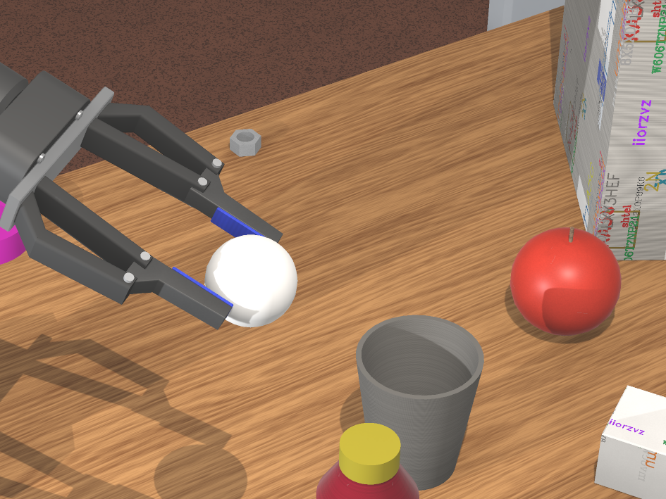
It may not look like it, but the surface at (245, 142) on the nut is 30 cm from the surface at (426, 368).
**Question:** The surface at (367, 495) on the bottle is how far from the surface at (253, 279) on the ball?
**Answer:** roughly 13.7 cm

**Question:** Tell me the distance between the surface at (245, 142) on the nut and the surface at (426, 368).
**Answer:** 30 cm

